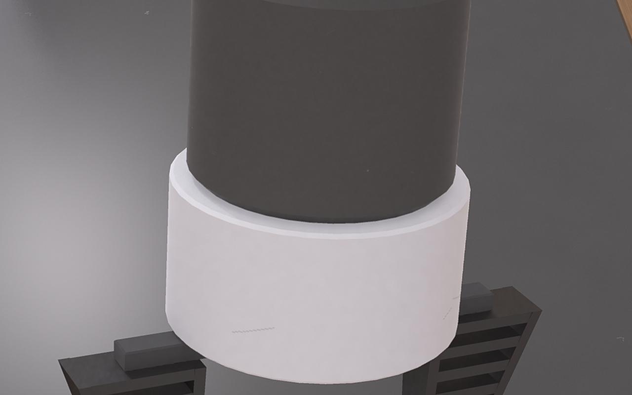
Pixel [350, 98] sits 47.7 centimetres from the camera.
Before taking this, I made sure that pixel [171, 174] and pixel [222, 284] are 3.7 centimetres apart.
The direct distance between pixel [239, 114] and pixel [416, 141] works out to 4.6 centimetres.
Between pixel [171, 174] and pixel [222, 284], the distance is 3.7 centimetres.
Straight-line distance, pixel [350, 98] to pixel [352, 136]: 1 centimetre.
